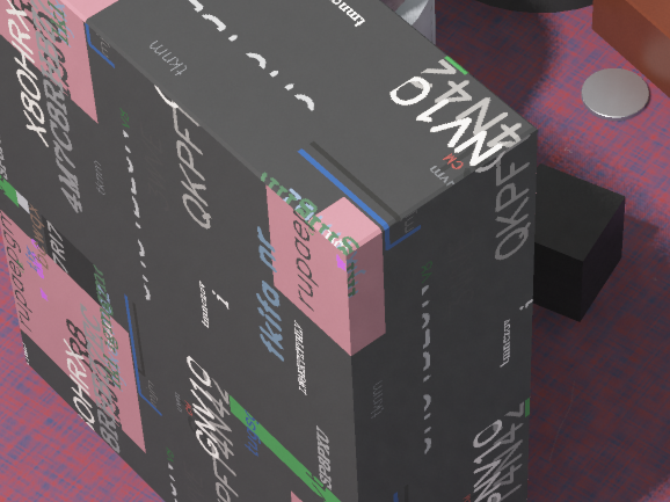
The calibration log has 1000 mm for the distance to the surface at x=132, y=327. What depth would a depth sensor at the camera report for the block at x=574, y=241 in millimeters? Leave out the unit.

1099

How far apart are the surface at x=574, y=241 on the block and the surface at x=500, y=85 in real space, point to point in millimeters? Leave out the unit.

125

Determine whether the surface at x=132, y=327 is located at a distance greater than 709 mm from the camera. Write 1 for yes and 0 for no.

1

